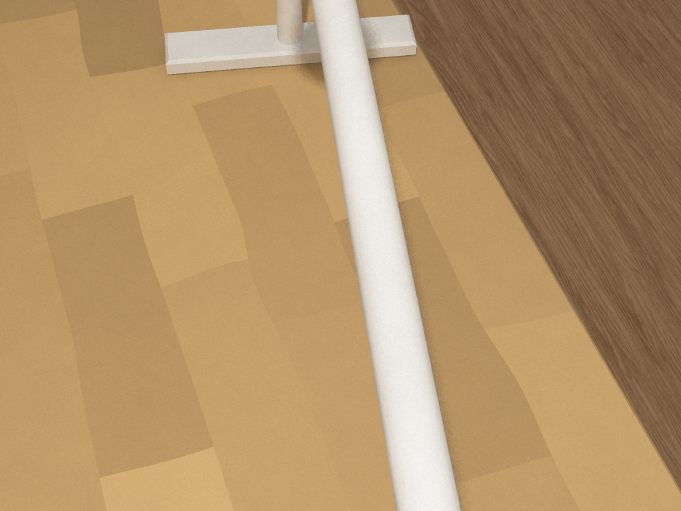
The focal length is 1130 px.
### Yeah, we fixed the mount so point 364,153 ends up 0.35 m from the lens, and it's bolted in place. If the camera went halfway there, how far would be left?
0.175 m.

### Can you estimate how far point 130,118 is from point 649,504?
0.377 m.

